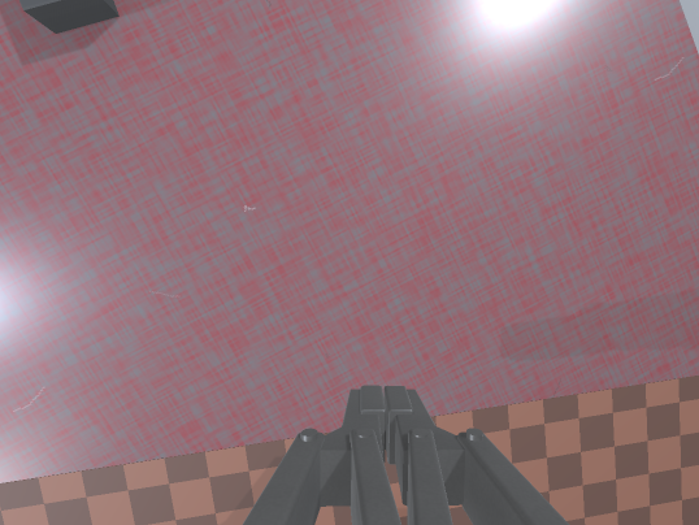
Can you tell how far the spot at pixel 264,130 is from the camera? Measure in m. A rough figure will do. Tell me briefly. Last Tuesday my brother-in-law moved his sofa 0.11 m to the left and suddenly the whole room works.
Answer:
The distance between the lens and the spot at pixel 264,130 is 0.19 m.
